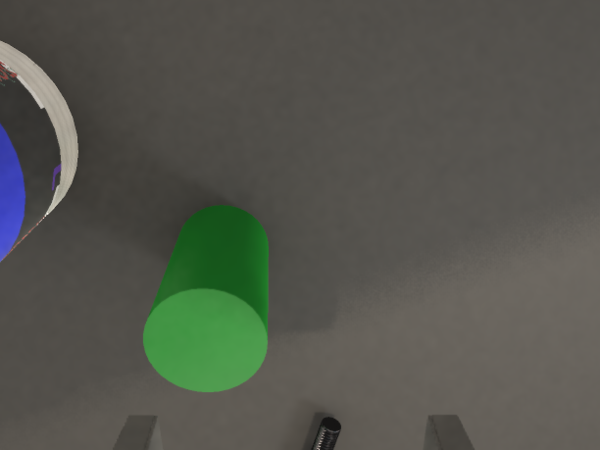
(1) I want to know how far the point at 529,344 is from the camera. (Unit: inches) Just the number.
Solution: 8
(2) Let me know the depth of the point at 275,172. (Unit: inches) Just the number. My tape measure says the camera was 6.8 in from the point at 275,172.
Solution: 6.8
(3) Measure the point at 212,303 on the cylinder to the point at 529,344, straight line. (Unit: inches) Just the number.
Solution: 5.2
